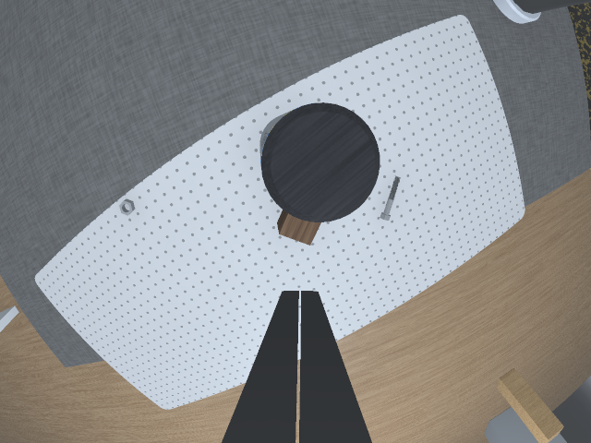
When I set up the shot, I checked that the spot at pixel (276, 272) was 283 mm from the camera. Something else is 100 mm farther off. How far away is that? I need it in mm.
383

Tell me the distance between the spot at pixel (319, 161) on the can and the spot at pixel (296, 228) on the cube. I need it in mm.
125

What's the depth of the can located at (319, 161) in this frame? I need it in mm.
118

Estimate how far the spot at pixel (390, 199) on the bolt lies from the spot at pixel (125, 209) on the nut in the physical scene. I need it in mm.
250

